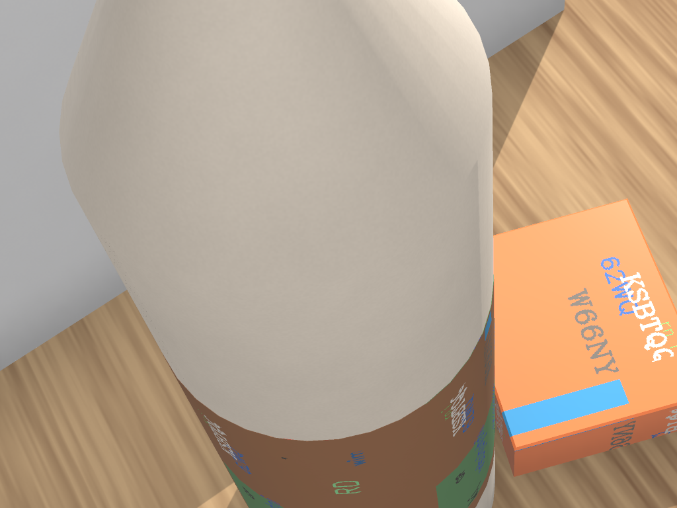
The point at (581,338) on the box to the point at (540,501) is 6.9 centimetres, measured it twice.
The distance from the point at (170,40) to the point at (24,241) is 29.3 centimetres.
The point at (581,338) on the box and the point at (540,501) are 6.9 centimetres apart.
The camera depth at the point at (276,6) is 23.5 centimetres.
